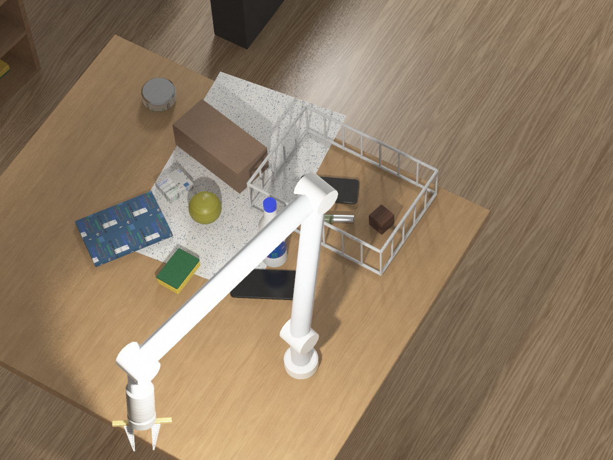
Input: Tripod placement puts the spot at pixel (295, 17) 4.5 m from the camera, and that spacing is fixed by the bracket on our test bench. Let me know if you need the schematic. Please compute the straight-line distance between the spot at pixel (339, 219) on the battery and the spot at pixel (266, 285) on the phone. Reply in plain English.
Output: 0.2 m
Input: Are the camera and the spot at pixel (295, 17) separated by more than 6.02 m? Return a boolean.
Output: false
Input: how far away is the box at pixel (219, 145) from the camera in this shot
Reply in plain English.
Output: 3.47 m from the camera.
